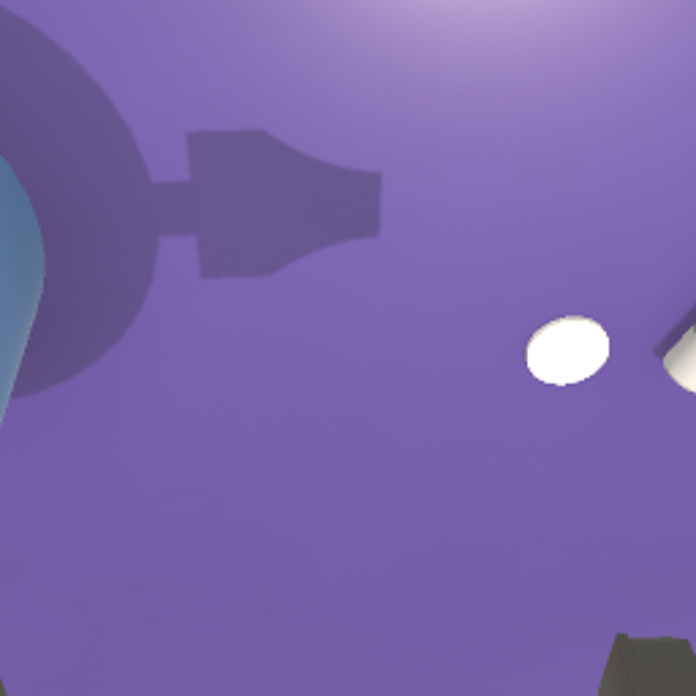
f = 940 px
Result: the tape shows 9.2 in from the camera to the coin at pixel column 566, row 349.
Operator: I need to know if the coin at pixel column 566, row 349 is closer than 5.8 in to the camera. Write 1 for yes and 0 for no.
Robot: 0
